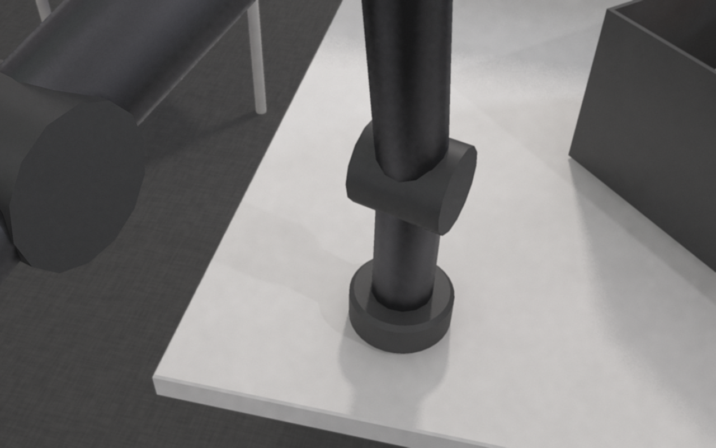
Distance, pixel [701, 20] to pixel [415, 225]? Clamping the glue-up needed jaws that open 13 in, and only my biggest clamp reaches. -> 17.5 in
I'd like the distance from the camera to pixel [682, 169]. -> 27.3 in
